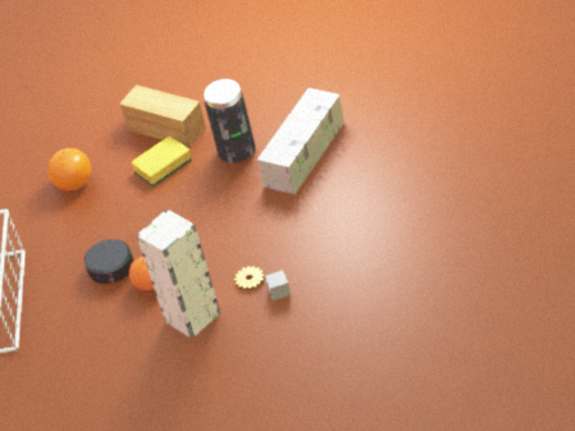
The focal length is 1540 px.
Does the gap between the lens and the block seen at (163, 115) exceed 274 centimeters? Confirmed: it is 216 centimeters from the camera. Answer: no
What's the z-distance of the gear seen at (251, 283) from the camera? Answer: about 196 centimeters
